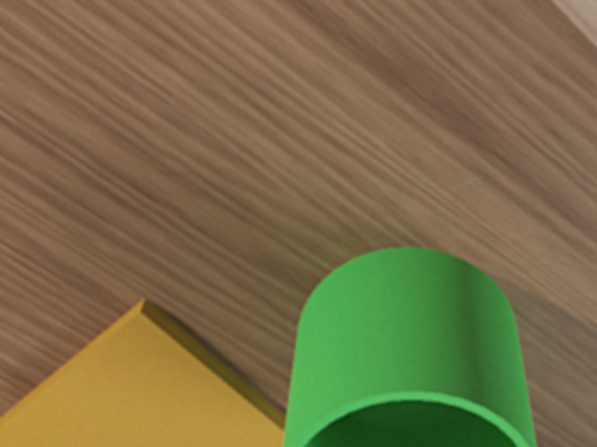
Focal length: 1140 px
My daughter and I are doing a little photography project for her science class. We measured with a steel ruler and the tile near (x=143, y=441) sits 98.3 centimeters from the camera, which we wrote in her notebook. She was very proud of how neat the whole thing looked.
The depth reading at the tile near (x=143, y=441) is 98.3 centimeters.
